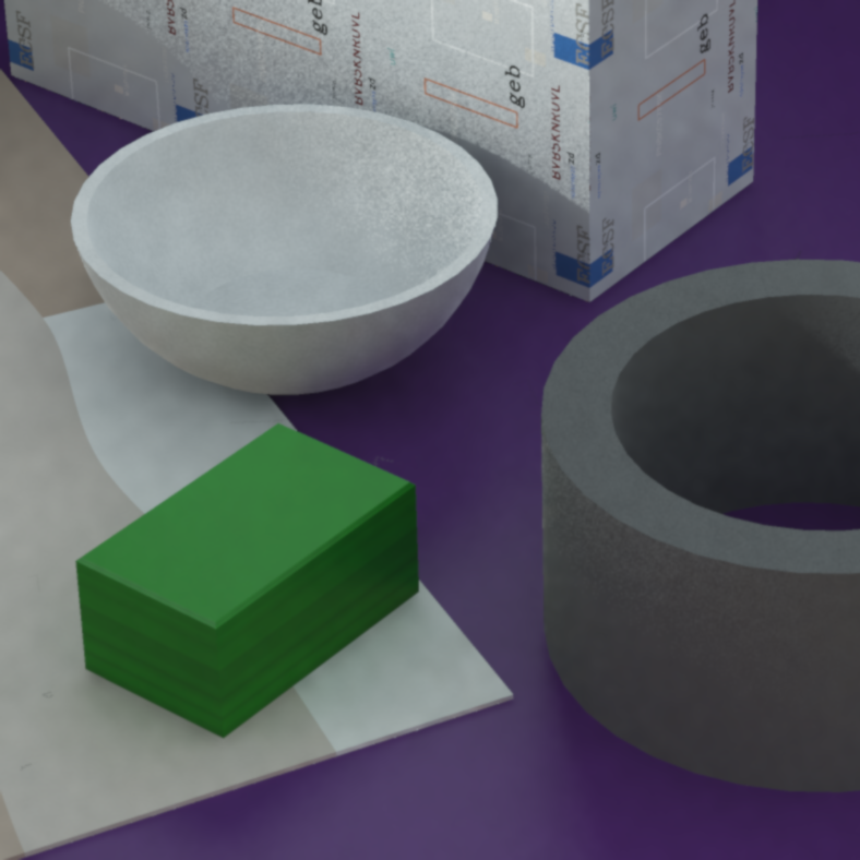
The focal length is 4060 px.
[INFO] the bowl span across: 81 millimetres
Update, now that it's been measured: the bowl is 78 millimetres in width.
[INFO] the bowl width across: 78 millimetres
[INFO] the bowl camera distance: 823 millimetres
